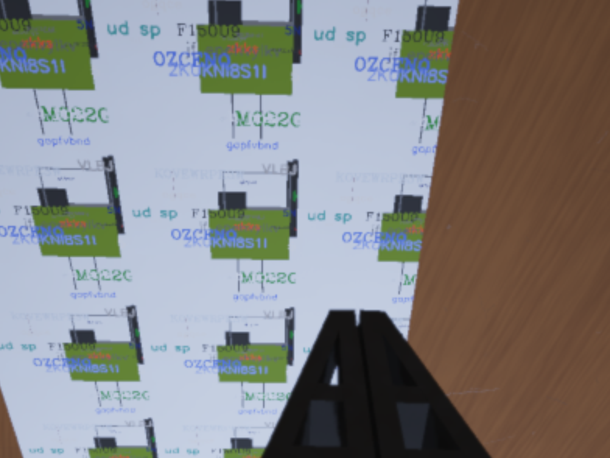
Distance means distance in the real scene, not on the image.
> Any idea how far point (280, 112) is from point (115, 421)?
Roughly 19.7 centimetres
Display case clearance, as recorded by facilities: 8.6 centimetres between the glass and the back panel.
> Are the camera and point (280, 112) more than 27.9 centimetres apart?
No
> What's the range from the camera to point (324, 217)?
Roughly 22.7 centimetres
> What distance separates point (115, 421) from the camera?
Roughly 28.7 centimetres
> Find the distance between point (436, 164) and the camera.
Roughly 21.6 centimetres
